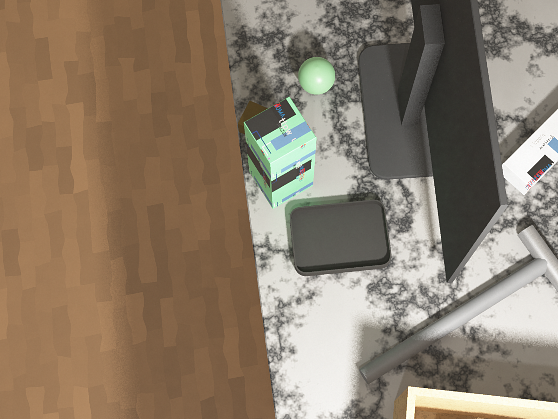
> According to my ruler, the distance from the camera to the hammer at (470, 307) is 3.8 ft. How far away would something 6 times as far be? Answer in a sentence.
Going by the figure you gave, it's 22.8 ft.
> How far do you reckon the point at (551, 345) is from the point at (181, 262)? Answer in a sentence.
I get 2.9 ft.
